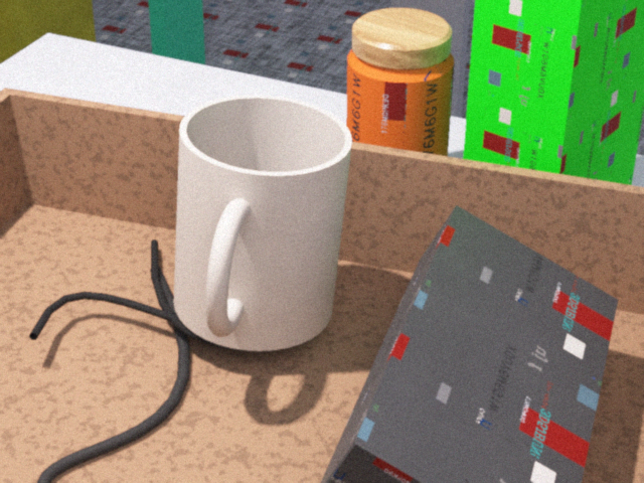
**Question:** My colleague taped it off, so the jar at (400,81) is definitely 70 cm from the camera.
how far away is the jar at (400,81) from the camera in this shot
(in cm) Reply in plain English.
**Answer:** Depth: 70 cm.

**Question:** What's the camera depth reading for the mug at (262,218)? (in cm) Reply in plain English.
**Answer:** The depth is 58 cm.

